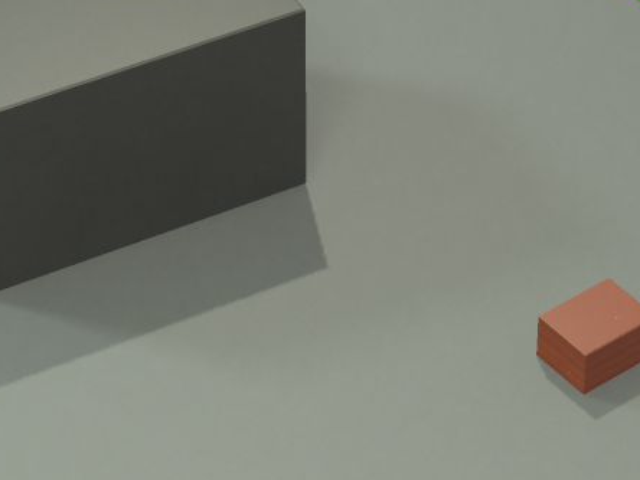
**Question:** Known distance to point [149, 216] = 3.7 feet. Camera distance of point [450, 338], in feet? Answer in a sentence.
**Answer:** It's 3.6 feet away.

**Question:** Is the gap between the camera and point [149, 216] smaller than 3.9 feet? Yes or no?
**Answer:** yes

